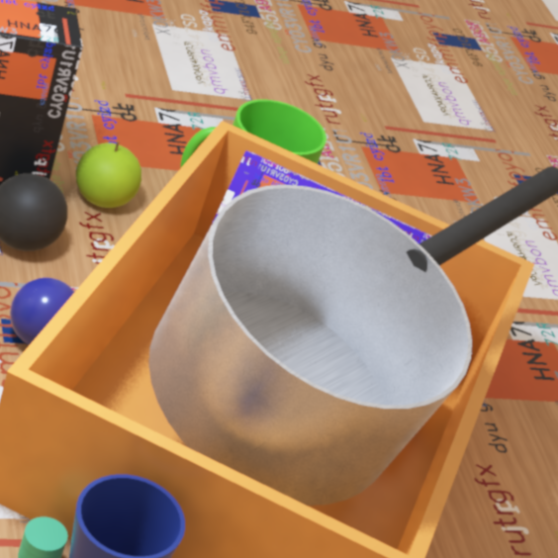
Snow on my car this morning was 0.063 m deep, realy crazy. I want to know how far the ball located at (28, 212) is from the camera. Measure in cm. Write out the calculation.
Real size ~ 6.5 cm
Edges: (1, 184), (55, 239)
Apparent size = sqrt((55 - 1)**2 + (239 - 184)**2) = 77 px
Focal length ~ 1480 px
Distance from the camera = focal length * real size / apparent size = 1480 * 6.5 / 77 = 124.9 cm
